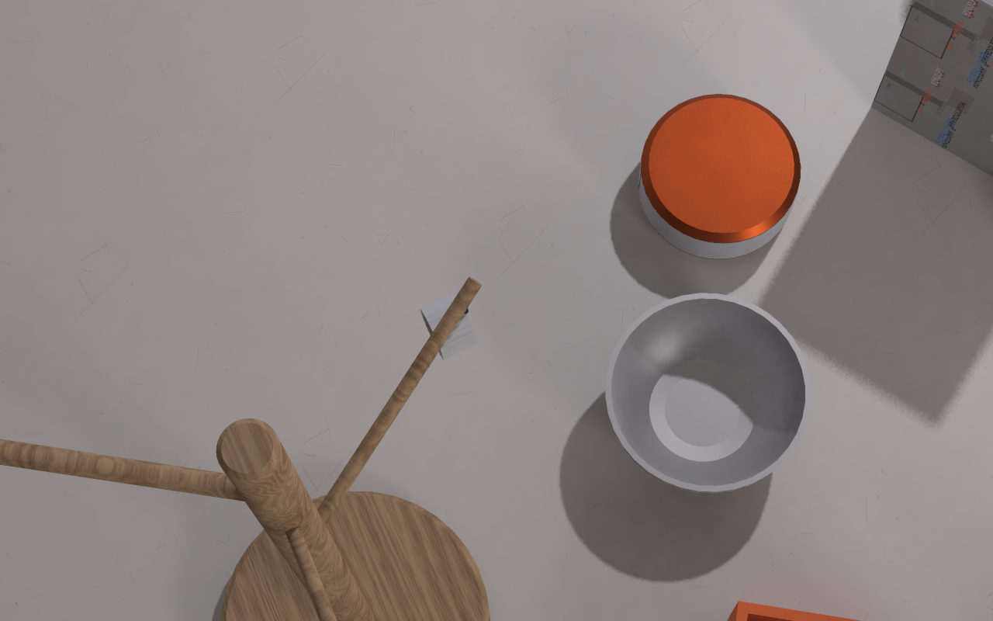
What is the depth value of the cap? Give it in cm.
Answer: The camera is separated from the cap by 78.5 centimetres.
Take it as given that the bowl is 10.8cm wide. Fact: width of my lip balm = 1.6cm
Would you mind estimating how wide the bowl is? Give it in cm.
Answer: The physical width of the bowl comes out to 10.8 centimetres.
